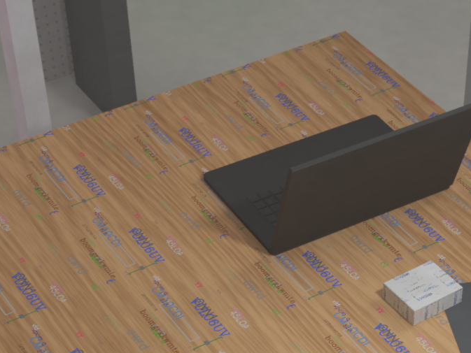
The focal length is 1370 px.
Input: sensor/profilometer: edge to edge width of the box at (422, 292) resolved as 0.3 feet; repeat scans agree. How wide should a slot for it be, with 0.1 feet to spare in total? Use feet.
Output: 0.4 feet.
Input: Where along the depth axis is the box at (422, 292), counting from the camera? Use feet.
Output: 6.2 feet.
